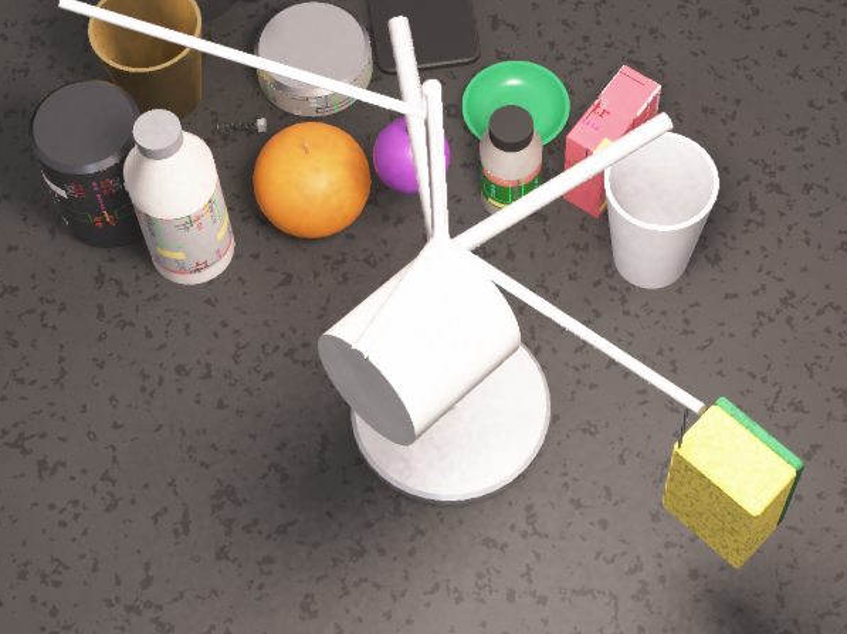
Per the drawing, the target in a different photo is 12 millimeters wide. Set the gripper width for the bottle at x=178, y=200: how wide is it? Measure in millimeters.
Width-wise, the bottle at x=178, y=200 comes in at 58 millimeters.
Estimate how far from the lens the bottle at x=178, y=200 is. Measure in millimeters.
Along the camera's viewing axis, the bottle at x=178, y=200 is 1194 millimeters out.
